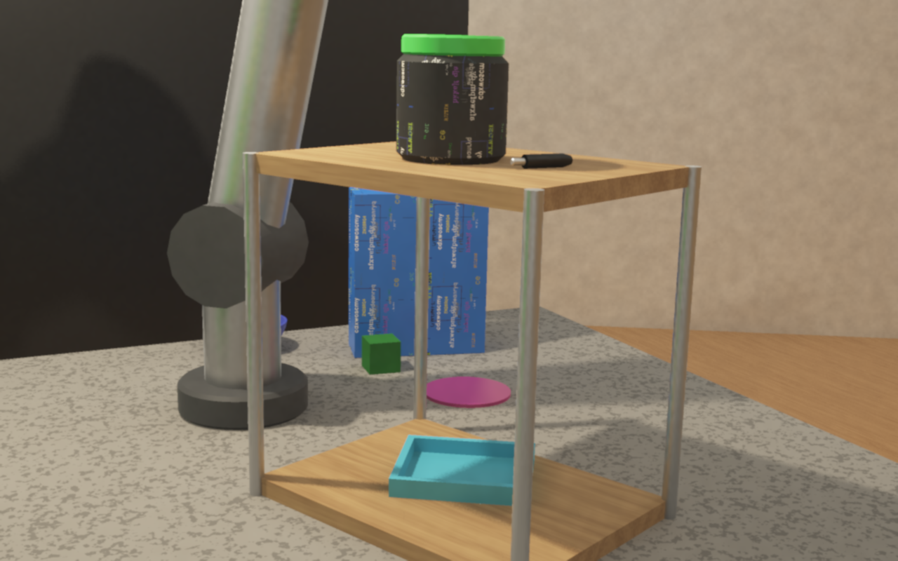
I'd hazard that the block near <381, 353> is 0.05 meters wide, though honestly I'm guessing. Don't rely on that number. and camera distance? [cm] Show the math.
Actual span ≈ 4.5 cm
Opposite edges: (362, 354), (400, 354)
Span in pixels = 400 - 362 = 38 px
Focal length ≈ 1060 px
Distance from the camera = focal length * actual span / span in pixels = 1060 * 4.5 / 38 = 125.5 cm
